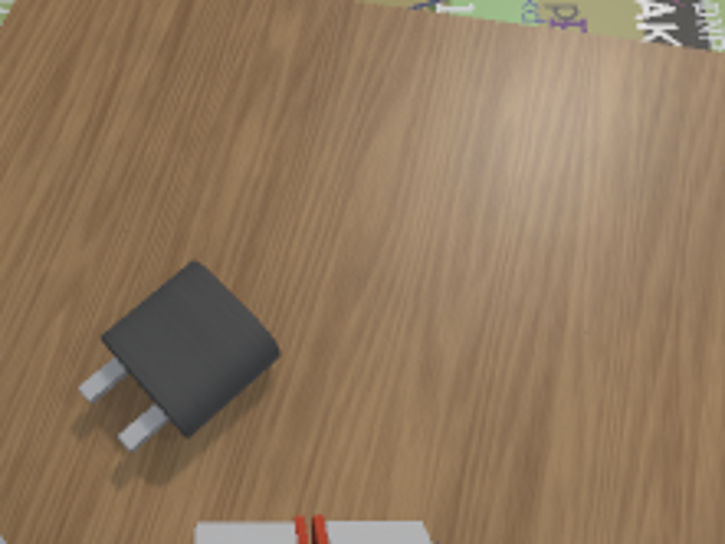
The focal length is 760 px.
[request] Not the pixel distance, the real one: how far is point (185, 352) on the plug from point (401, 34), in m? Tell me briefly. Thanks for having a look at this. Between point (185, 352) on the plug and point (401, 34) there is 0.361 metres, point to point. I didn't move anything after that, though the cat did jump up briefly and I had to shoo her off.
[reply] 0.361 metres
